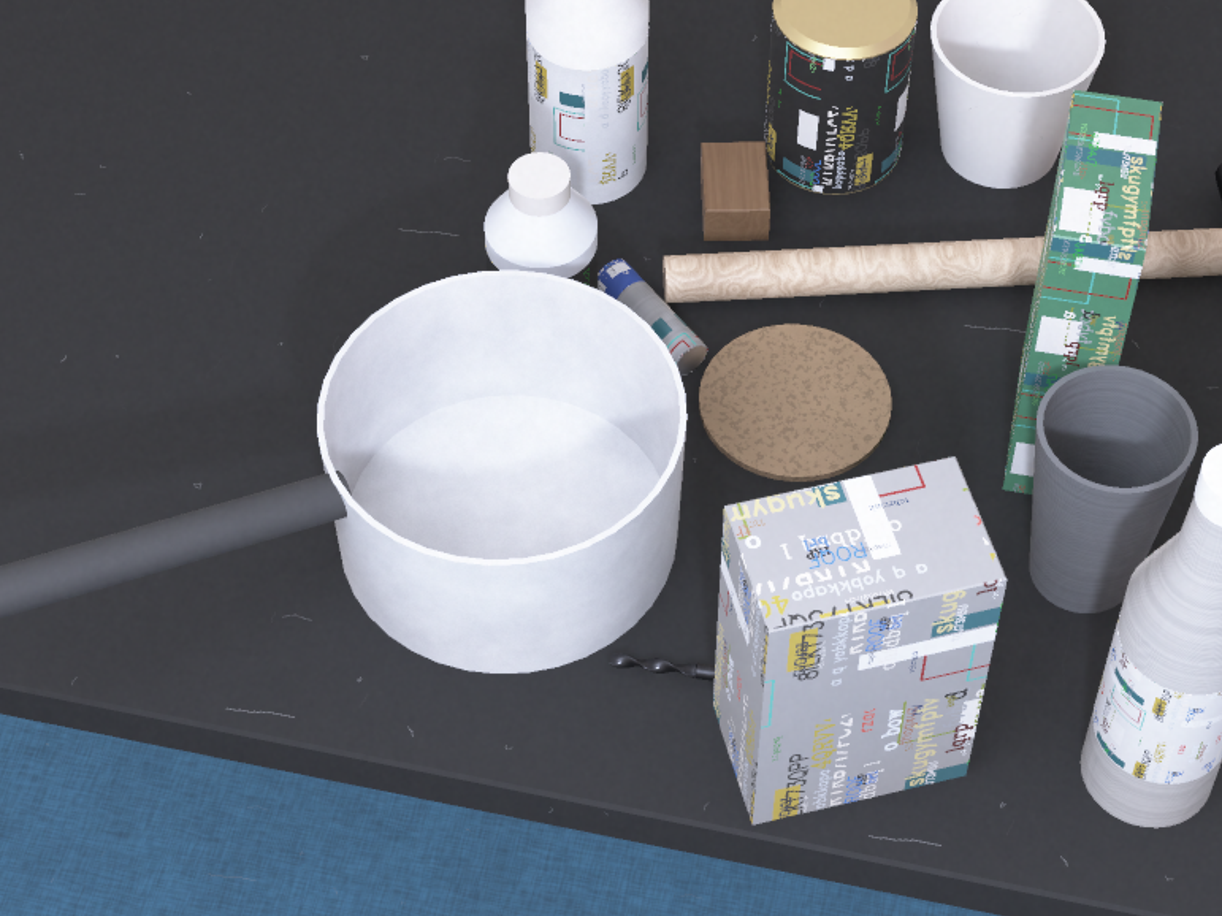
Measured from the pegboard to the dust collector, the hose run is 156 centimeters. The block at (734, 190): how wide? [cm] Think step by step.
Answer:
Distance from the camera ≈ 140.2 cm
Endpoints: (702, 192), (767, 190)
Size in the image = √((767 - 702)² + (192 - 190)²) = 65 px
Focal length ≈ 2680 px
Real size = distance from the camera · size in the image / focal length = 140.2 · 65 / 2680 = 3.4 cm
